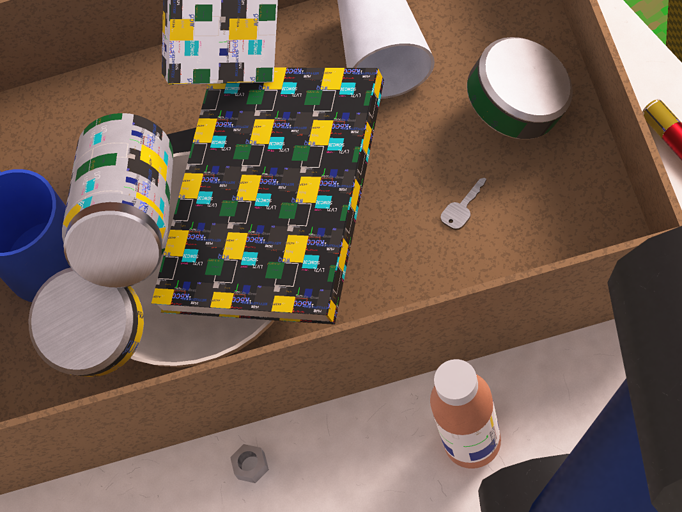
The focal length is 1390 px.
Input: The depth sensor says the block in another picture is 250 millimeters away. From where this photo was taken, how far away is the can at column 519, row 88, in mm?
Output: 1143
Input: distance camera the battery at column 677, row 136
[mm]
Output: 1155
